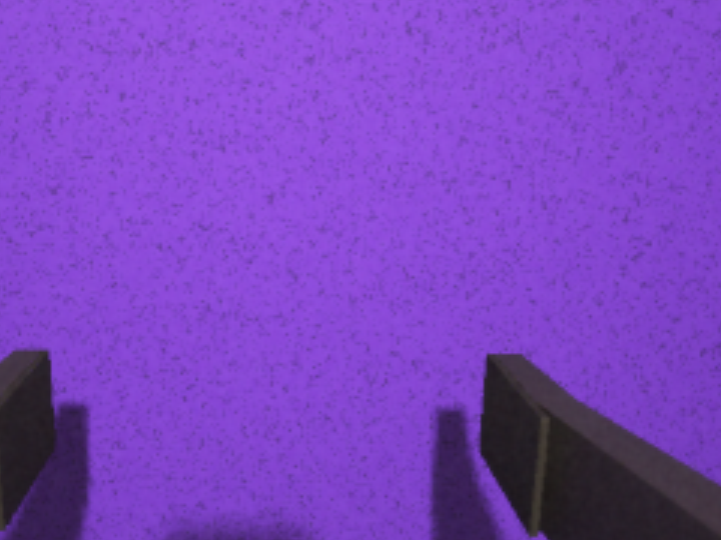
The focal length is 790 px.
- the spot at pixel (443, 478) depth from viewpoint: 9.2 inches
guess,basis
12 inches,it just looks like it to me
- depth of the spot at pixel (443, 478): 9.2 inches
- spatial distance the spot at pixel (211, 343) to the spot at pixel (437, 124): 3.3 inches
